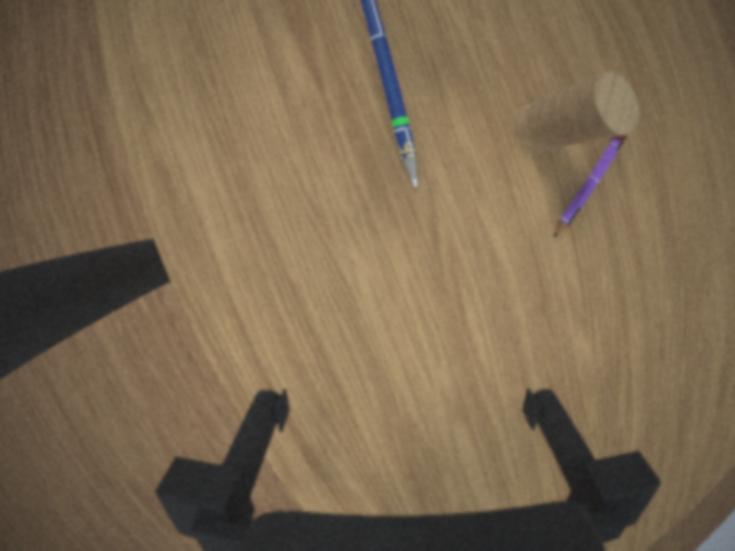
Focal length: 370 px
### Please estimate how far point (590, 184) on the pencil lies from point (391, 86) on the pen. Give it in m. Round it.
They're about 0.13 m apart.

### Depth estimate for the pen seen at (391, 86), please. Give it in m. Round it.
Approximately 0.17 m.

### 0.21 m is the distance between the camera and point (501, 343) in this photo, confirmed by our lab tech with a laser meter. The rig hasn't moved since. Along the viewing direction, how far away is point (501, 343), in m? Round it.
Depth: 0.21 m.

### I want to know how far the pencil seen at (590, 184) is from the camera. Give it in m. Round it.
0.19 m.

